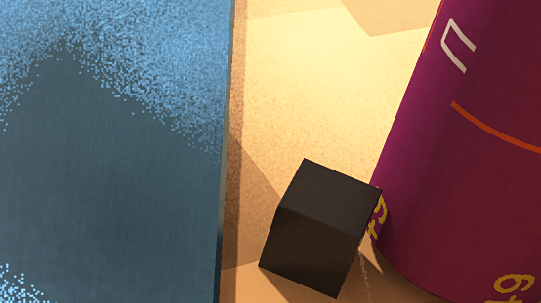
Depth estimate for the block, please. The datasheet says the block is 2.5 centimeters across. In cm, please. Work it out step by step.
Physical size ≈ 2.5 cm (as stated)
Endpoints: (276, 210), (360, 244)
Size in the image = √((360 − 276)² + (244 − 210)²) = 91 px
Focal length ≈ 1270 px
Distance from the camera = focal length × physical size / size in the image = 1270 × 2.5 / 91 = 34.9 cm
